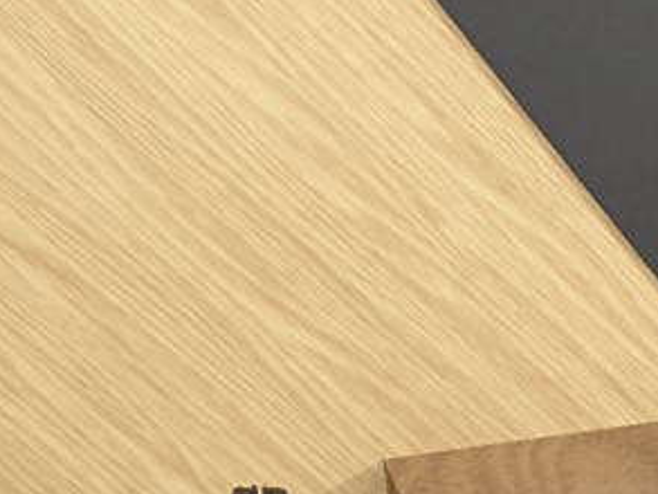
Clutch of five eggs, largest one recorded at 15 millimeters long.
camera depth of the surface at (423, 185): 234 millimeters
